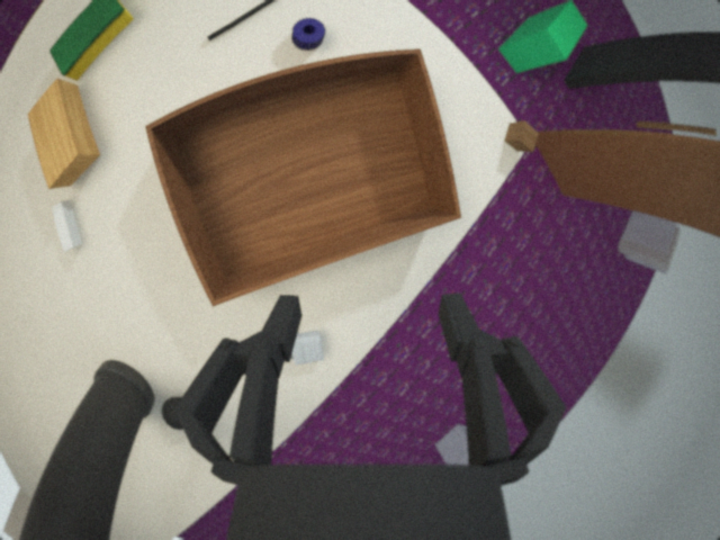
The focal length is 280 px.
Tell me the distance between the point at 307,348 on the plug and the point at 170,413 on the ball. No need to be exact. Approx. 19 centimeters
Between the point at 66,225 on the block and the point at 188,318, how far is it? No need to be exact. Approx. 17 centimeters
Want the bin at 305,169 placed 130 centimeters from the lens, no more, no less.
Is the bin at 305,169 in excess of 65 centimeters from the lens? No
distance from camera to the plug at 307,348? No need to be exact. Approx. 28 centimeters
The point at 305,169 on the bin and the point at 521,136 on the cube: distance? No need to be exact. Approx. 24 centimeters
